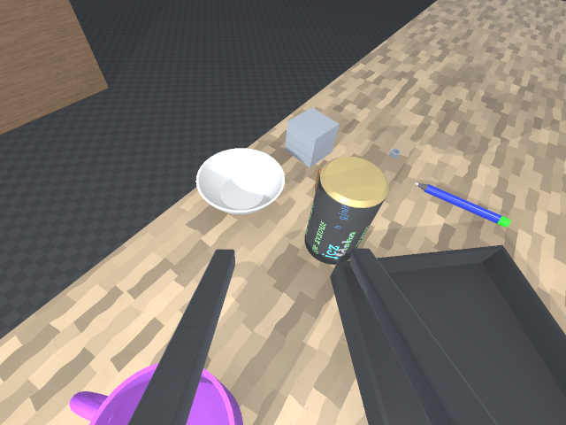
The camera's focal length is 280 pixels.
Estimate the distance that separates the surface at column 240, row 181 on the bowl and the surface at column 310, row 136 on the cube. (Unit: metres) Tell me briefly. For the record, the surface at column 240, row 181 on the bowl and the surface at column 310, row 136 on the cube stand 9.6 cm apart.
From what you told me, 0.096 m.
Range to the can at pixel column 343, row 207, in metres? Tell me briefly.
The depth is 0.197 m.
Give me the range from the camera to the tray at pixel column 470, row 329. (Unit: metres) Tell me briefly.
0.238 m from the camera.
